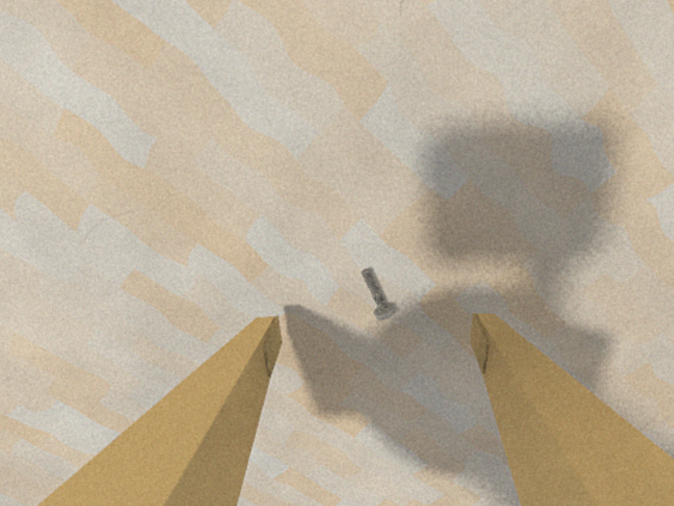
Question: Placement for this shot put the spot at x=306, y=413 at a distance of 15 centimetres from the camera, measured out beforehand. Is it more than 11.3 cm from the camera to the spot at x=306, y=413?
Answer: Yes.

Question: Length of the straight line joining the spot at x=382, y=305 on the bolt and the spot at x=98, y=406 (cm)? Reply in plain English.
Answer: I get 11.6 cm.

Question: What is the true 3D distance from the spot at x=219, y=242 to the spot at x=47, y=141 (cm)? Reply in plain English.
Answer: I get 5.1 cm.

